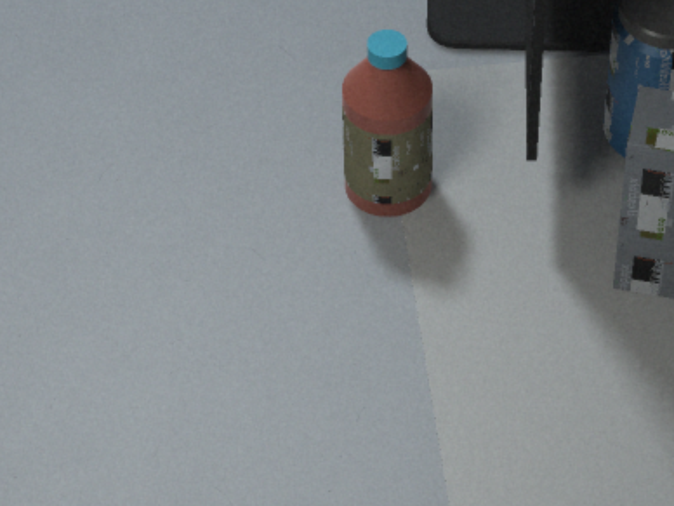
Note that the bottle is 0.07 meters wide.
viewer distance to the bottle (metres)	1.82
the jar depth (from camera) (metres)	1.84
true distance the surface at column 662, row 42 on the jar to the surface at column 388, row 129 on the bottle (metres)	0.23
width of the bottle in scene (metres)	0.07
